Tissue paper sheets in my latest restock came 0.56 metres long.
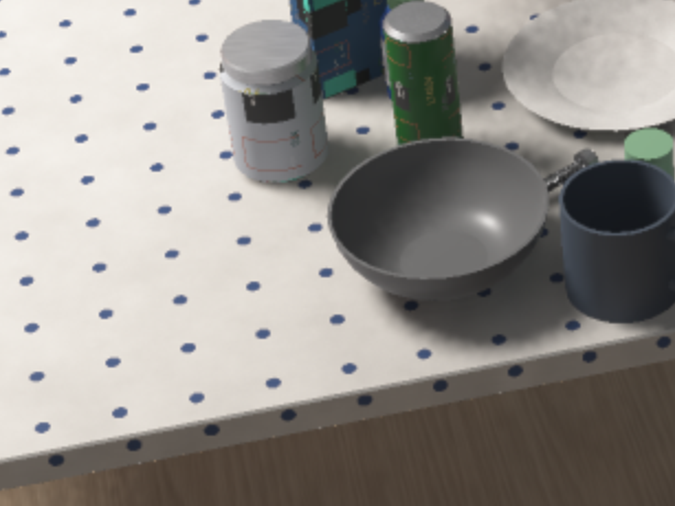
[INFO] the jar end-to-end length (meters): 0.13
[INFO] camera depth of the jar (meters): 2.25
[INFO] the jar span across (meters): 0.08
